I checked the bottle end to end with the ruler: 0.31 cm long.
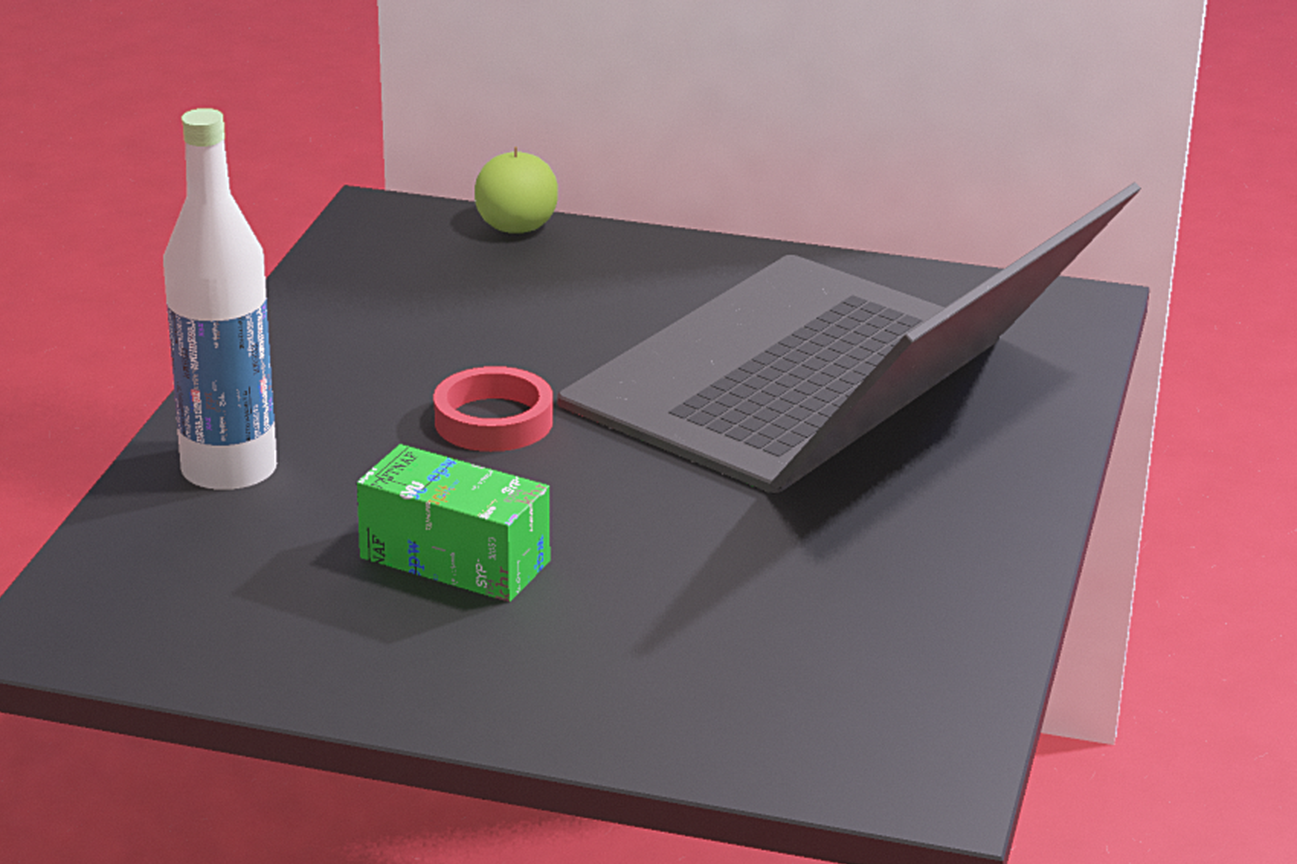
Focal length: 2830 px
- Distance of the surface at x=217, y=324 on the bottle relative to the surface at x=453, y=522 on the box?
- Roughly 0.25 metres.
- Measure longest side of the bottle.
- It looks closer to 0.31 metres, so I'd double-check that 0.31 cm.
